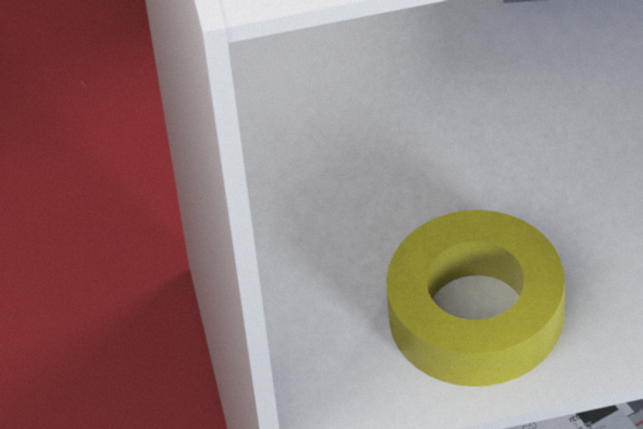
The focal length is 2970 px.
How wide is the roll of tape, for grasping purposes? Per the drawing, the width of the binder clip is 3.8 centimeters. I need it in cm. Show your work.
Distance ≈ 96.8 cm
Edges: (387, 298), (563, 298)
Span in the image = 563 - 387 = 176 px
True span = distance · span in the image / focal length = 96.8 · 176 / 2970 = 5.7 cm
